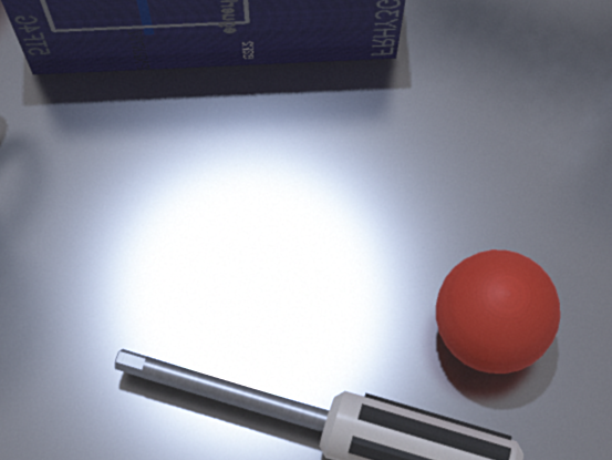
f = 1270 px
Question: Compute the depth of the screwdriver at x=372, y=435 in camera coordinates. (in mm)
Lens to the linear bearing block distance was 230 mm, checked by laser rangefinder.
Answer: ~423 mm

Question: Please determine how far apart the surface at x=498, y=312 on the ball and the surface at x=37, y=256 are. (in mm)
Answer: ~171 mm

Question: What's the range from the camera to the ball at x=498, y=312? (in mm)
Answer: ~419 mm

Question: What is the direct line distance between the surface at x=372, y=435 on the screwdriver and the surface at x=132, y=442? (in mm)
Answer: ~86 mm

